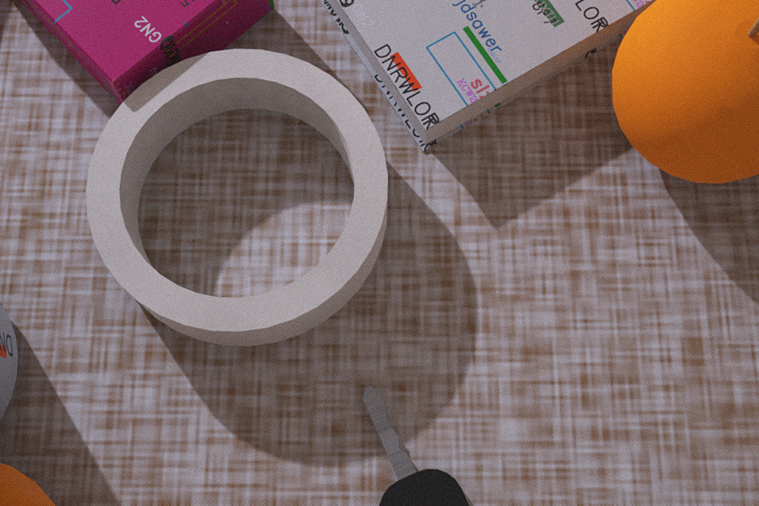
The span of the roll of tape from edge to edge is 9.7 cm.
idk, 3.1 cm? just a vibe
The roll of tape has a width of 9.7 cm.
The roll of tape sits 32.1 cm from the camera.
